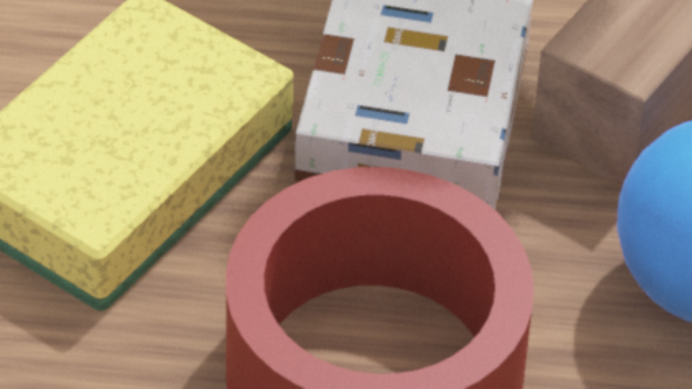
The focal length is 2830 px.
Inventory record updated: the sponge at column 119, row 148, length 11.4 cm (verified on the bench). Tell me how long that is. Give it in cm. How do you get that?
Physical size ≈ 11.4 cm, as given
Answer: 11.4 cm
